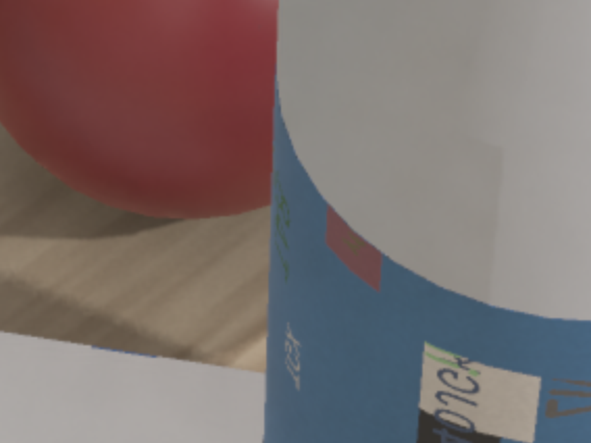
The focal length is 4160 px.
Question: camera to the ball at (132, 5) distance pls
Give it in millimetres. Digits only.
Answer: 496

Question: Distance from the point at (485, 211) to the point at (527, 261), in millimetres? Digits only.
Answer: 7

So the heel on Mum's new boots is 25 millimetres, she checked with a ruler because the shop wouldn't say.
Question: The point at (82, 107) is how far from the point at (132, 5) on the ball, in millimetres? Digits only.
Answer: 15

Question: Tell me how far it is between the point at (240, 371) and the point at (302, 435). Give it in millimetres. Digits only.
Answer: 87

